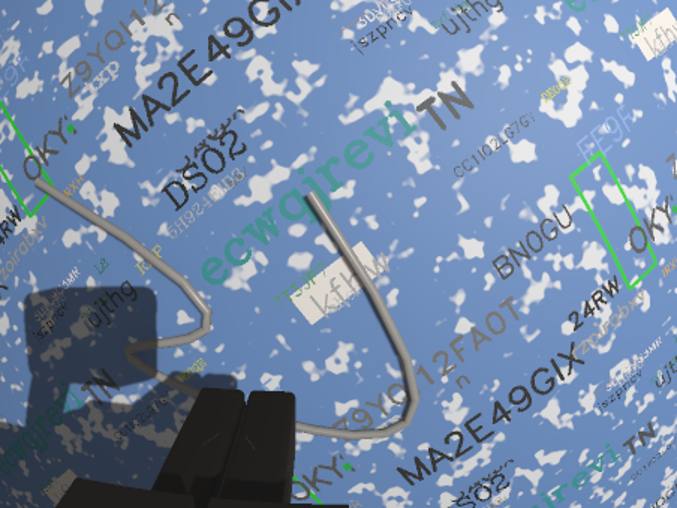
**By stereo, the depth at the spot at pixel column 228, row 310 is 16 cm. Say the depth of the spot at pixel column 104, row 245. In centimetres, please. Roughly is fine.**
16 cm

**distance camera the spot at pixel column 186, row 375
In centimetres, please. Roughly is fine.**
16 cm

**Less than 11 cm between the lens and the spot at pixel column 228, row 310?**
No

